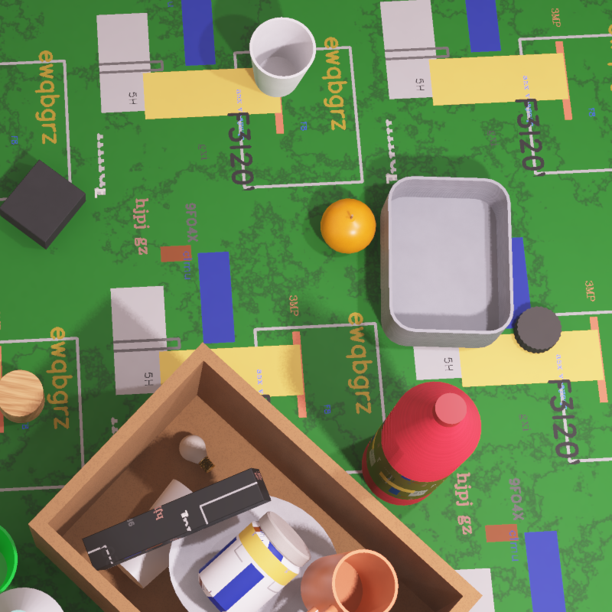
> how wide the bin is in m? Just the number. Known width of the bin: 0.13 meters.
0.13
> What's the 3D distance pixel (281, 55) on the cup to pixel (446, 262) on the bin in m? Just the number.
0.28
